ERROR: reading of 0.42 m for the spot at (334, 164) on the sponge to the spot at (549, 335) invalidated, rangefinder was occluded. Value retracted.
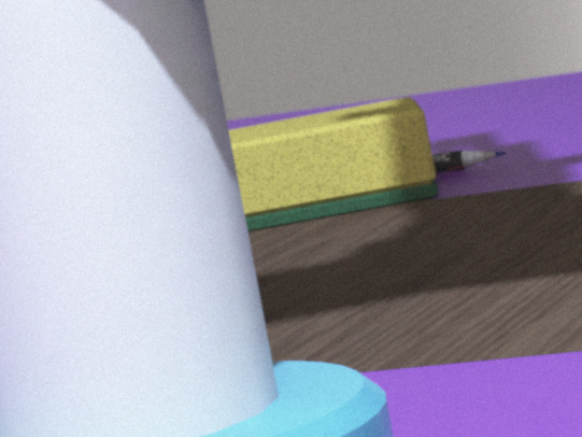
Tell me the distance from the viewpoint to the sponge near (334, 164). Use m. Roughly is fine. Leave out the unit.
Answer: 1.04
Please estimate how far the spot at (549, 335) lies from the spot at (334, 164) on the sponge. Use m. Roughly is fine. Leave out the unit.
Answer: 0.34
